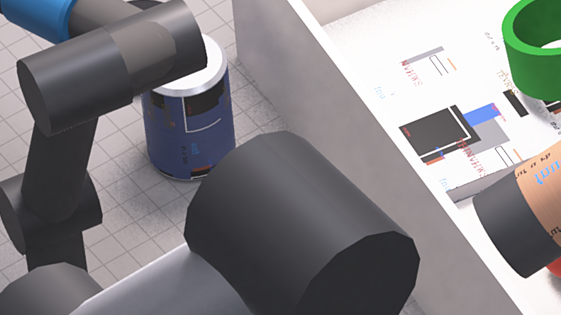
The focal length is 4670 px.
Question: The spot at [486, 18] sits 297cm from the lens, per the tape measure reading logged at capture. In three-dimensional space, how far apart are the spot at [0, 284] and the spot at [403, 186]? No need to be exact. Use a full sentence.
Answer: The Euclidean distance from the spot at [0, 284] to the spot at [403, 186] measures 27cm.

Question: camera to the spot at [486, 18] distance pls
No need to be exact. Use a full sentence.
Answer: The spot at [486, 18] has a depth from the camera of 297cm.

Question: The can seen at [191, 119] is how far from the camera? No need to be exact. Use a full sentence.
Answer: Measured from the camera, the can seen at [191, 119] is 285cm away.

